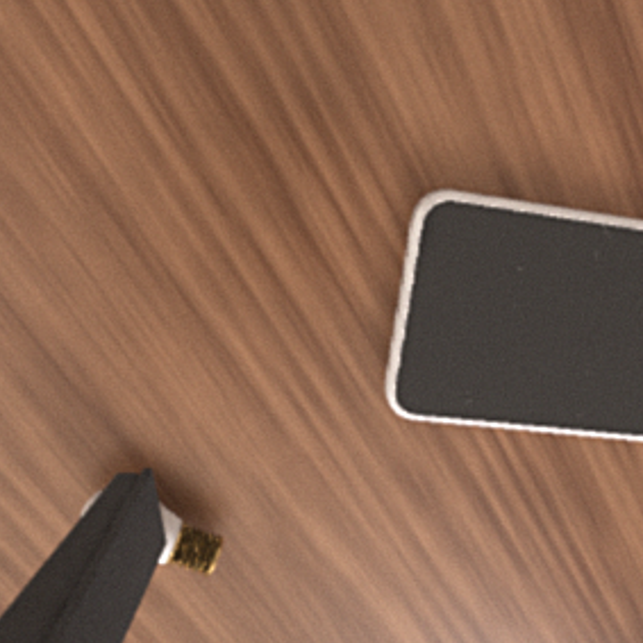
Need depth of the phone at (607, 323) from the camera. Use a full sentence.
The phone at (607, 323) is at a depth of 23.4 cm.
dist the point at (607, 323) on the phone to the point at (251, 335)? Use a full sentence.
From the point at (607, 323) on the phone to the point at (251, 335) it is 10.7 cm.
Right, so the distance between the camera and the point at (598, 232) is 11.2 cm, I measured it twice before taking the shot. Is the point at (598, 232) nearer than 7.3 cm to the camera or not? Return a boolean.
false
